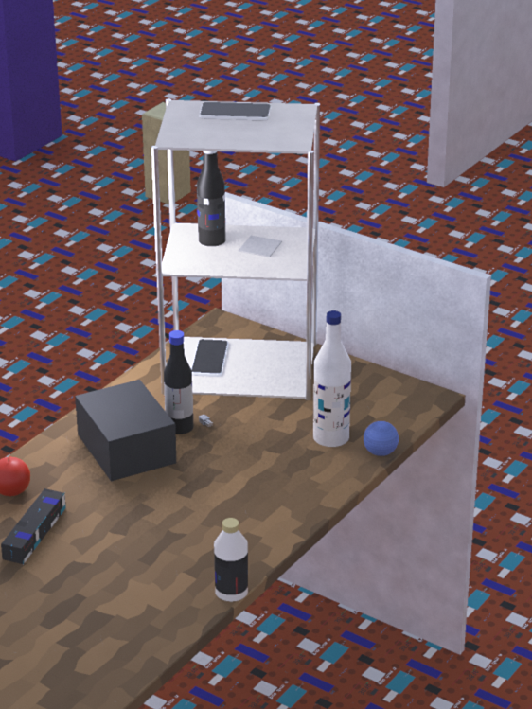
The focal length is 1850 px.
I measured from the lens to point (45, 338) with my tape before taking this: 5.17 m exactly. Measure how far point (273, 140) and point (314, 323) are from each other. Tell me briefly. The straight-line distance between point (273, 140) and point (314, 323) is 0.51 m.
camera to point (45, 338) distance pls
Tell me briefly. The z-distance from the camera to point (45, 338) is 5.17 m.
